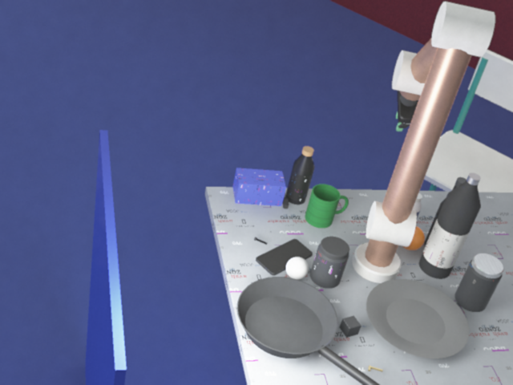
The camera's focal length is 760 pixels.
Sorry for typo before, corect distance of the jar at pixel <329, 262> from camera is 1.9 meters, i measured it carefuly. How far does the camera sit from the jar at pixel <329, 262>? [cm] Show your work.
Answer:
Distance from the camera ~ 190.0 cm (as stated)
So the depth is 190.0 cm.
